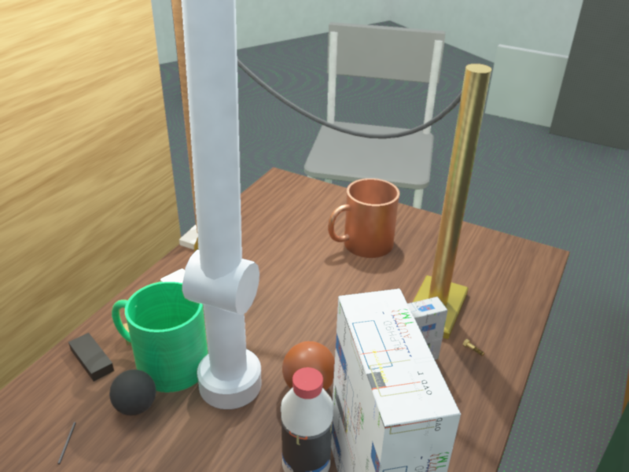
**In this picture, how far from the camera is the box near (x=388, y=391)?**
Approximately 19.6 inches.

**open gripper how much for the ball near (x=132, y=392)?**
Approximately 2 inches.

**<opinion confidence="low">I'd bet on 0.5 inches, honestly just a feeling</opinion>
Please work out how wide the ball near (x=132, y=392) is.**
Approximately 2 inches.

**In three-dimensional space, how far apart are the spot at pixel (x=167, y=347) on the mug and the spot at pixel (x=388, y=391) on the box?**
Approximately 13 inches.

